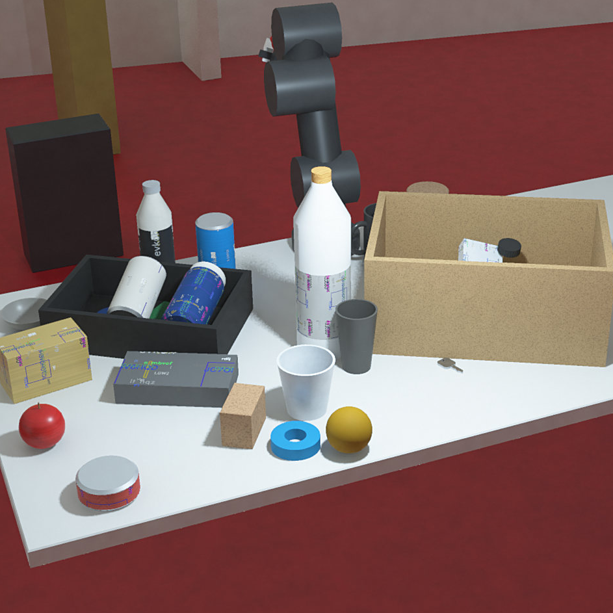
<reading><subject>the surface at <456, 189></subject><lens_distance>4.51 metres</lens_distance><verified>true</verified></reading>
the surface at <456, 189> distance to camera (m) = 4.51
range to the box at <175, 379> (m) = 2.07
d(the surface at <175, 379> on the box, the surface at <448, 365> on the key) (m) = 0.48
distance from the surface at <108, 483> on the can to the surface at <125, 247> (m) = 2.39
